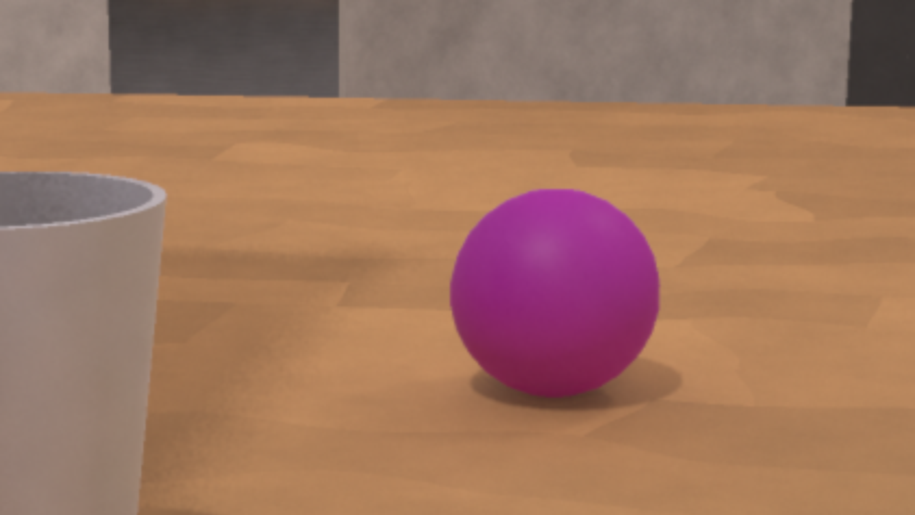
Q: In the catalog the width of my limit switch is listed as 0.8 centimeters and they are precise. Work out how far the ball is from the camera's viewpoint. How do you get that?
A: Physical span ≈ 6.5 cm
Endpoints: (481, 366), (628, 218)
Span in pixels = √((628 − 481)² + (366 − 218)²) = 209 px
Focal length ≈ 2300 px
Depth = focal length × physical span ÷ span in pixels = 2300 × 6.5 ÷ 209 = 71.5 cm
